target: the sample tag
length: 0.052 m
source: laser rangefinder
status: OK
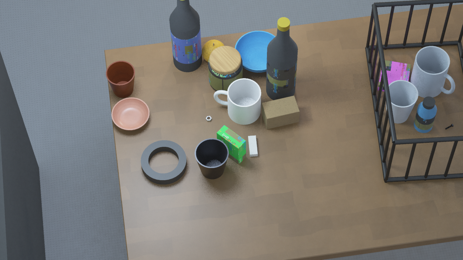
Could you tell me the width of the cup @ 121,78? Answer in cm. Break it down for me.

Distance from the camera ≈ 297.9 cm
Endpoints: (107, 79), (134, 79)
Apparent span = 134 - 107 = 27 px
Focal length ≈ 1150 px
Actual span = distance from the camera × apparent span / focal length = 297.9 × 27 / 1150 = 7.0 cm
